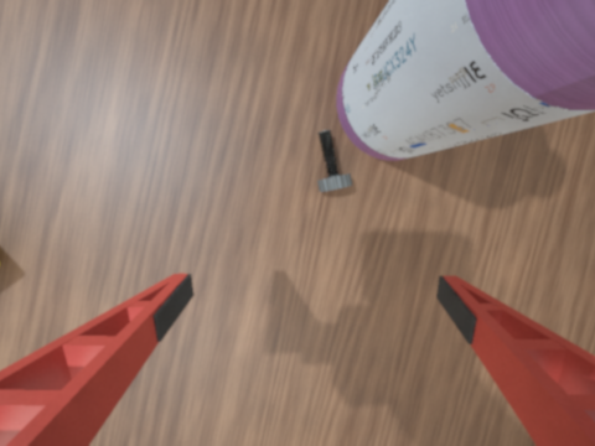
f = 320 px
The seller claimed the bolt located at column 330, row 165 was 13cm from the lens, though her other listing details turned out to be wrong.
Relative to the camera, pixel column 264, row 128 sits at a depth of 18cm.
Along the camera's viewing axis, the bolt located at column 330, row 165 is 17cm out.
